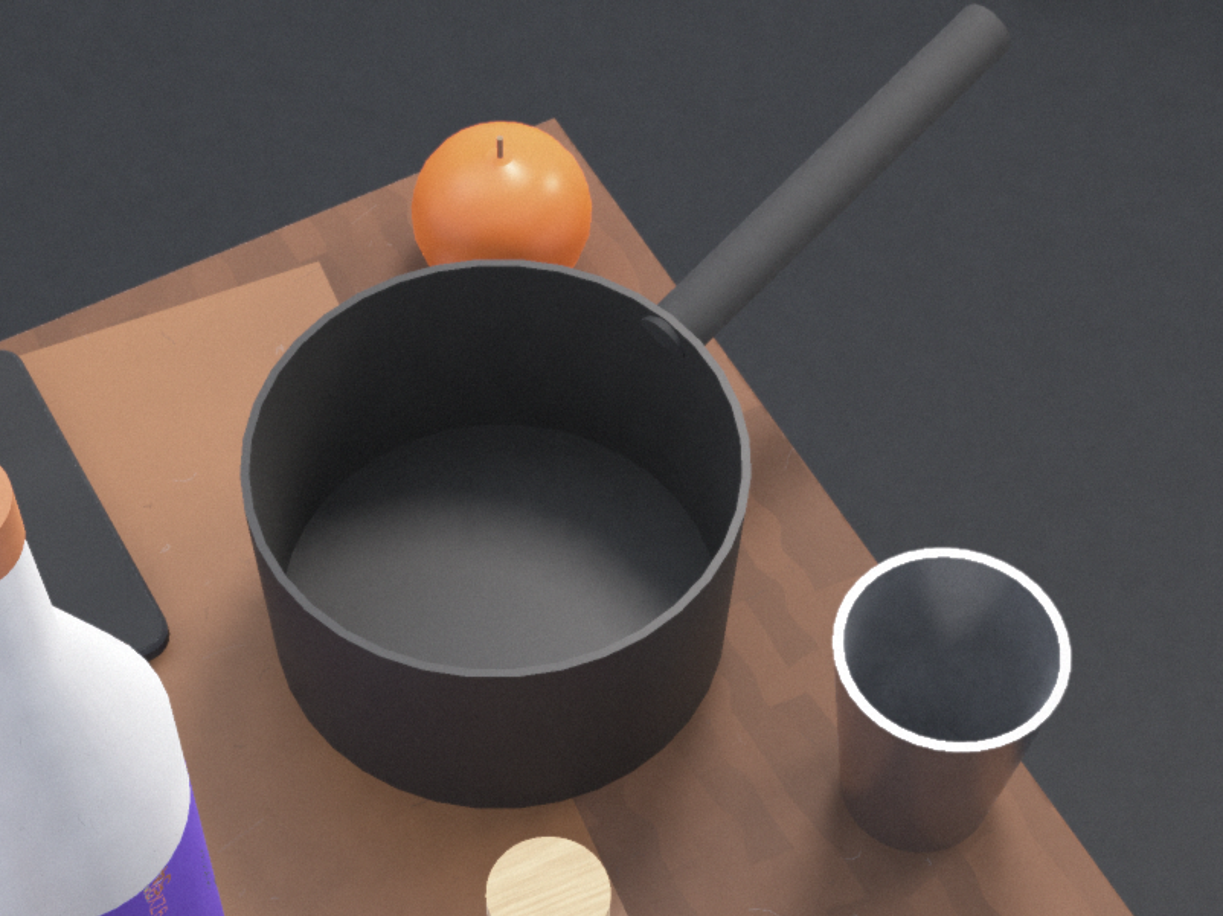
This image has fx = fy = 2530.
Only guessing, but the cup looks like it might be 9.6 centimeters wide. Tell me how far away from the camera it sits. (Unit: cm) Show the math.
Physical size ≈ 7.1 cm
Opposite edges: (834, 634), (1024, 754)
Apparent size = √((1024 - 834)² + (754 - 634)²) = 225 px
Distance = focal length × physical size / apparent size = 2530 × 7.1 / 225 = 79.8 cm
